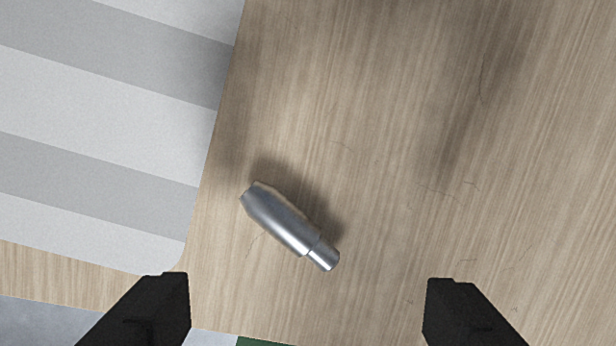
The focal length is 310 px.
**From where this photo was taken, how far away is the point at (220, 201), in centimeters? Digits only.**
13

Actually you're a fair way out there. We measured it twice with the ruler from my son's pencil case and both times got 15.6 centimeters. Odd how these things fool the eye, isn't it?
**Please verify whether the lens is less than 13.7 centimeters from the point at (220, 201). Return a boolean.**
false

